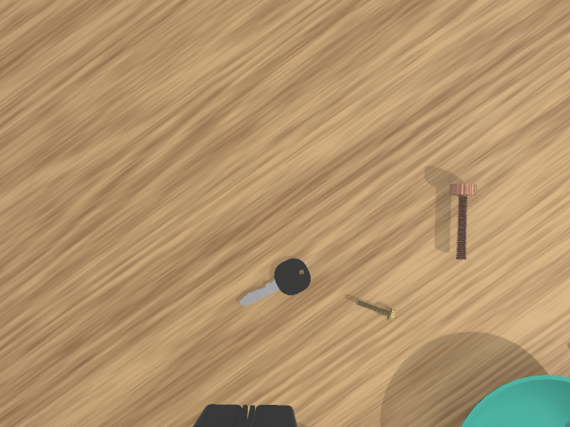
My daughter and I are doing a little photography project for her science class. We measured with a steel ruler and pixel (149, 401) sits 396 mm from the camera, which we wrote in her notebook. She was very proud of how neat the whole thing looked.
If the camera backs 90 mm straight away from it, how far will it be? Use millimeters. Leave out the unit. 486
